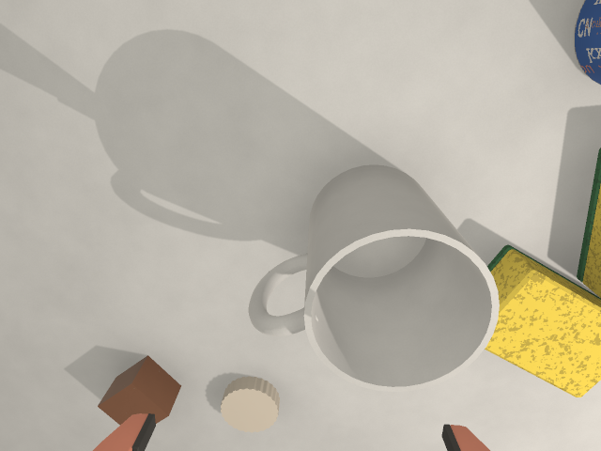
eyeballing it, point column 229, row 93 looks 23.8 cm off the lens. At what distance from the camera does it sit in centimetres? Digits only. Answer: 24.1
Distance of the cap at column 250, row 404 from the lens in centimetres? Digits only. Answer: 31.6
